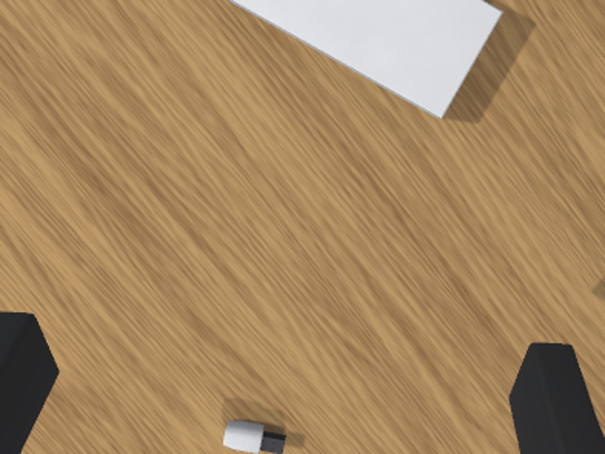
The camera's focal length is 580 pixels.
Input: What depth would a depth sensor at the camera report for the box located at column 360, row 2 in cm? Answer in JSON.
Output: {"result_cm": 25.3}
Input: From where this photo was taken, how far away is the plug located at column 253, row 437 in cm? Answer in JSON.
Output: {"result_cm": 30.9}
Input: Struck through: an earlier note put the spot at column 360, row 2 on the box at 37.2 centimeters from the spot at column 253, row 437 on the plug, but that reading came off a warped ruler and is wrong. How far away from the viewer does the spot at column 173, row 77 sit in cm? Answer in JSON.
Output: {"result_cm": 28.7}
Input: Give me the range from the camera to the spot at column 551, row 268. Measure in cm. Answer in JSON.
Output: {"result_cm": 29}
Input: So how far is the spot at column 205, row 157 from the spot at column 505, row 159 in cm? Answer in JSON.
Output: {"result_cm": 15}
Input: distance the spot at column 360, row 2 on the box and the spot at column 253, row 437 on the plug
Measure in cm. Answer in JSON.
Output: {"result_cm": 22.3}
